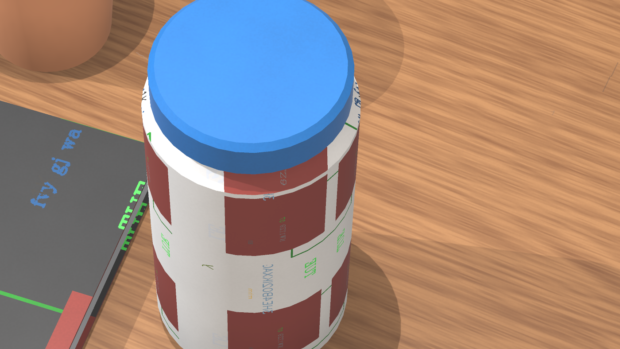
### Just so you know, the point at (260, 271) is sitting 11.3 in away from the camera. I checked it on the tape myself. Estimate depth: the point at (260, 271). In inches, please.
11.3 in

